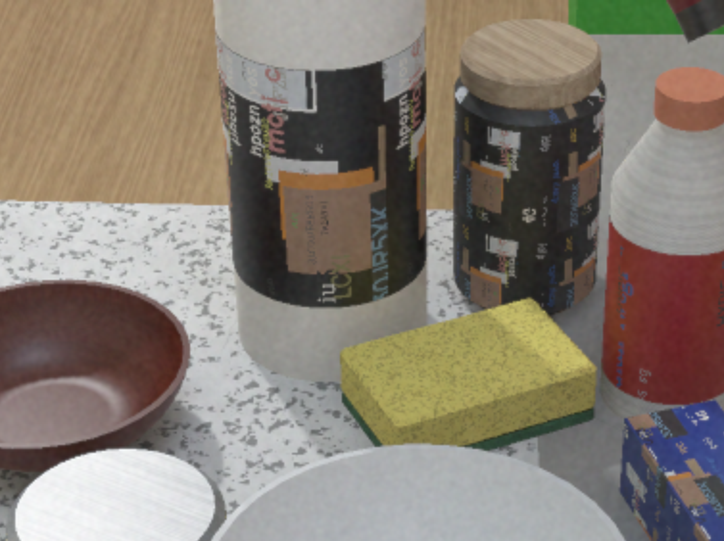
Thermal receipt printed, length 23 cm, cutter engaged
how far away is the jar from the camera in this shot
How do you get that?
Physical size ~ 6.6 cm
Edges: (454, 162), (599, 169)
Size in the image = sqrt((599 - 454)**2 + (169 - 162)**2) = 145 px
Focal length ~ 2060 px
Depth = focal length * physical size / size in the image = 2060 * 6.6 / 145 = 93.8 cm
